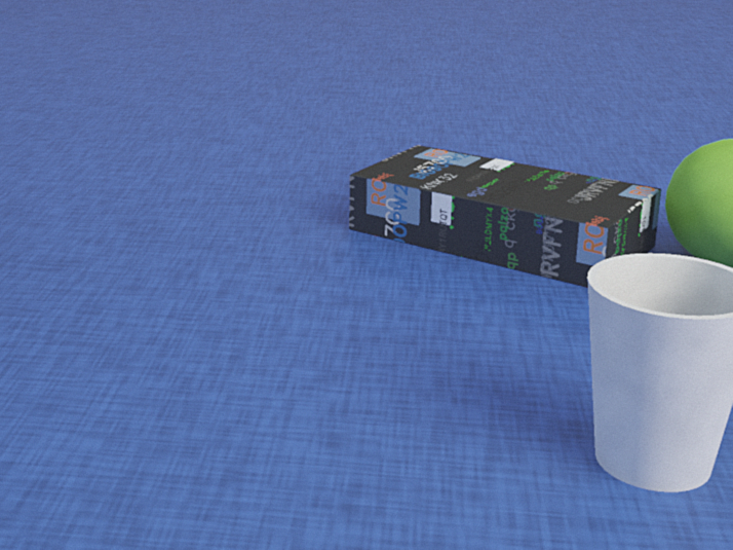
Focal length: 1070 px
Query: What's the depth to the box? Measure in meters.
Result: The camera is 0.66 m from the box.
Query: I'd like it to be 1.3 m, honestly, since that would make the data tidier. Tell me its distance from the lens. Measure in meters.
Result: Its depth is about 0.66 m.
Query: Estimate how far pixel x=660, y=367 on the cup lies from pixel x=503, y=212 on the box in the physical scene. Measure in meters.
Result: roughly 0.25 m
